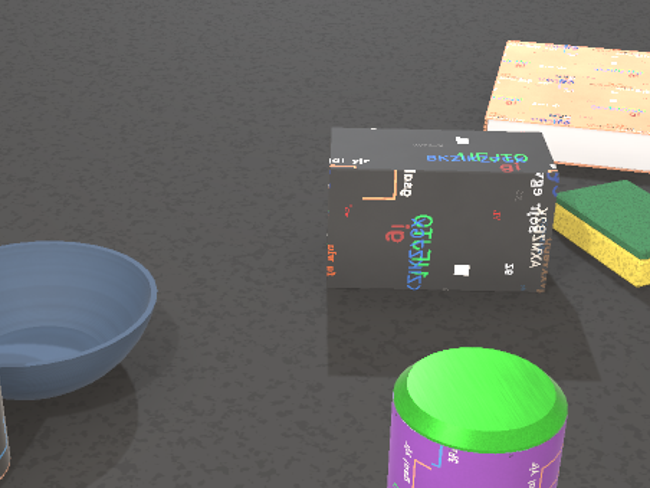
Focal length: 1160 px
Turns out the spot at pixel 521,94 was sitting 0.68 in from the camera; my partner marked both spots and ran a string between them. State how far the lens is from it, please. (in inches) That 0.68 in doesn't fit this picture. I'd estimate 35.1 in.
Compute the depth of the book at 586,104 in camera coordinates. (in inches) 34.4 in
